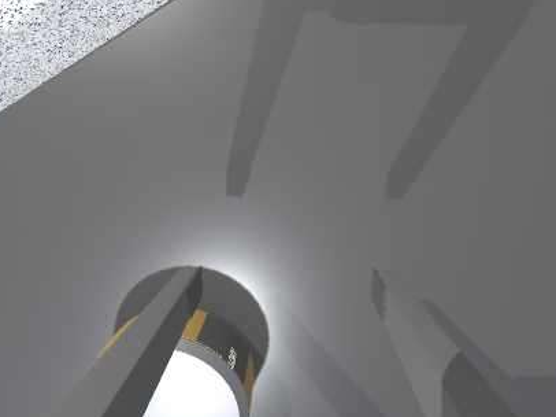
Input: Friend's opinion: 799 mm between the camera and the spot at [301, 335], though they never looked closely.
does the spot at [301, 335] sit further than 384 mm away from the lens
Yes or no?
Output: no
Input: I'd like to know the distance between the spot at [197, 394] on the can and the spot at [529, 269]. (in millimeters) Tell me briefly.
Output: About 185 mm.
